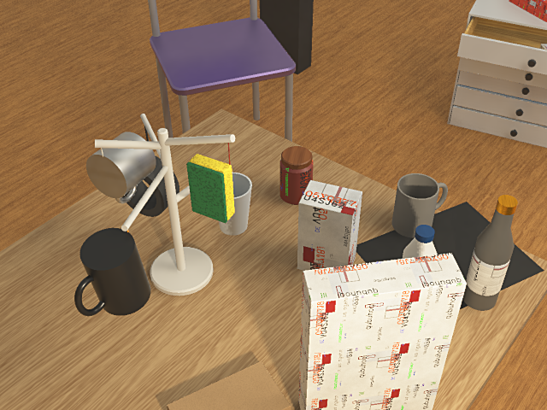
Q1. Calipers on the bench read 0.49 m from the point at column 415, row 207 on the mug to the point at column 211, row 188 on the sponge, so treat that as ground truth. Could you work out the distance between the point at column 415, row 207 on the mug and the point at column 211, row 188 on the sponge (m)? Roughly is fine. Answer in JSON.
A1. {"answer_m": 0.49}

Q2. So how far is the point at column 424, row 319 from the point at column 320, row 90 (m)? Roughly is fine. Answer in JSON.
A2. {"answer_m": 2.55}

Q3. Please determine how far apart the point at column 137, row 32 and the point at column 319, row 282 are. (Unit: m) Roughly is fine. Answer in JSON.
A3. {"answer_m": 3.25}

